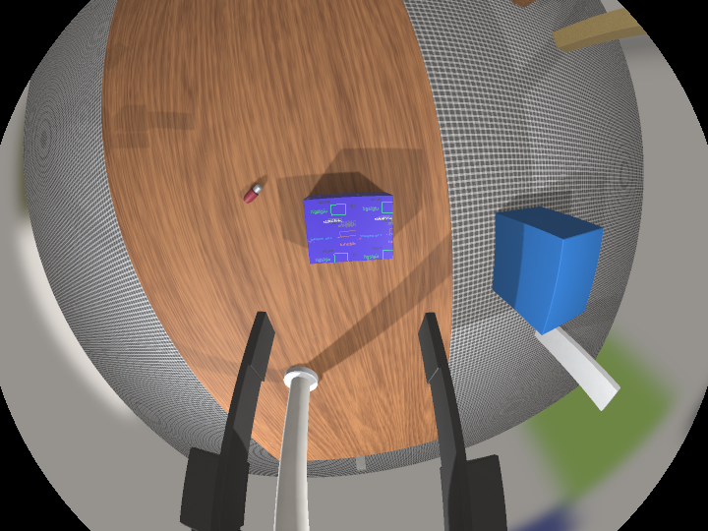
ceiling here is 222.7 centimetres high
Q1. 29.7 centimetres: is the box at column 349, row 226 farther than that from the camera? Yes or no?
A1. yes

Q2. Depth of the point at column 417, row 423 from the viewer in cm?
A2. 71 centimetres

